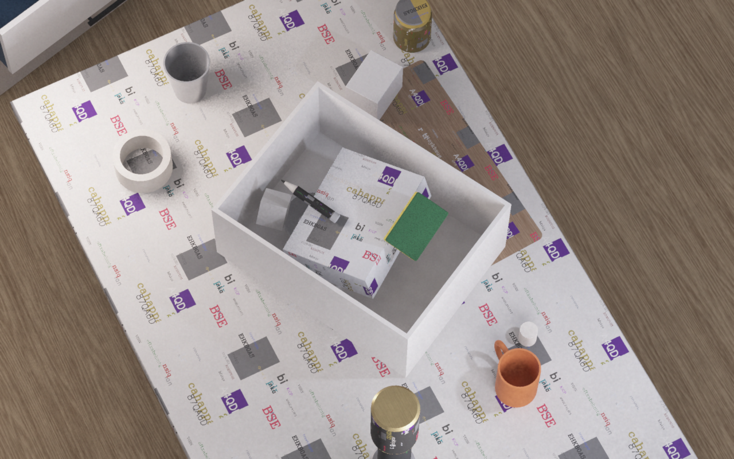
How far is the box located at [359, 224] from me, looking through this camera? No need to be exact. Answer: around 13 feet
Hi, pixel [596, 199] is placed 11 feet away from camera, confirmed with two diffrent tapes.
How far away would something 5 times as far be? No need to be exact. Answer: 55 feet
